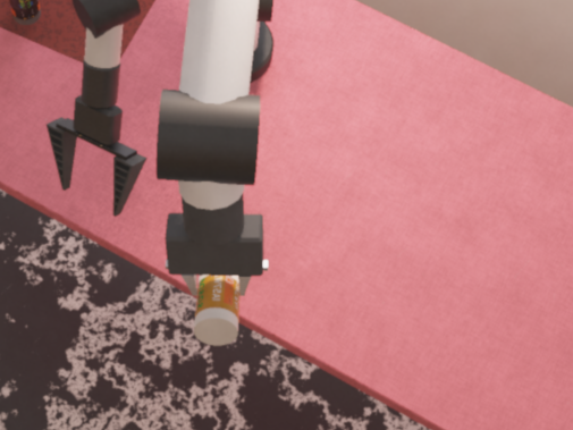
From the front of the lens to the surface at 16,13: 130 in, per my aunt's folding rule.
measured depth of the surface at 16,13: 130 in
